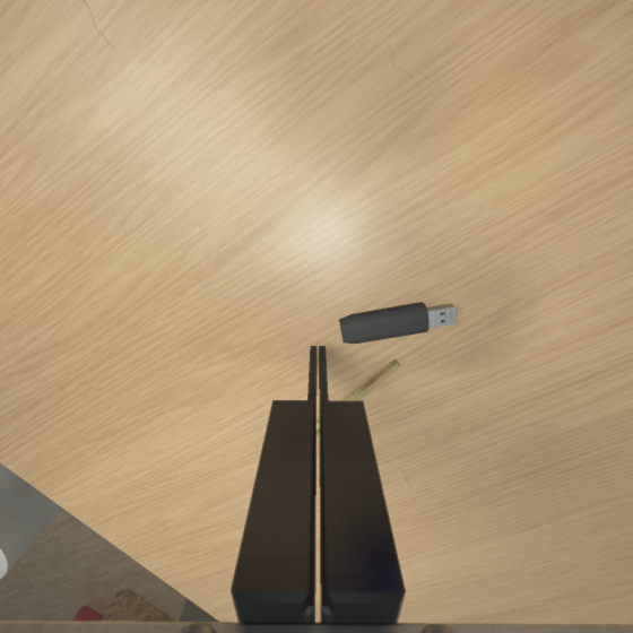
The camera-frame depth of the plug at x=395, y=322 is 11.8 centimeters.
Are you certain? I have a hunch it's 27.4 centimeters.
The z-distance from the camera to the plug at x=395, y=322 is 11.8 centimeters.
